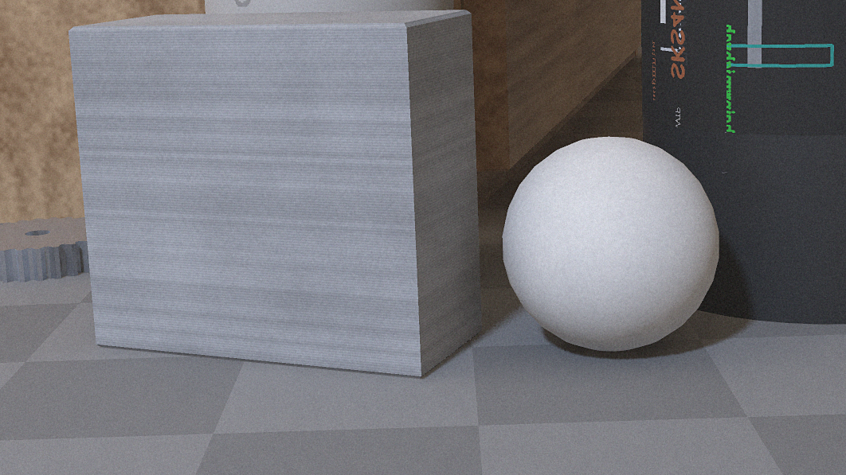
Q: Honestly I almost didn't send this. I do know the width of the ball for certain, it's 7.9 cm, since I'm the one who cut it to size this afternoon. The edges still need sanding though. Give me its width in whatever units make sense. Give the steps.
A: Actual size: about 7.9 cm (given)
No estimate is needed, so the answer is 7.9 cm.
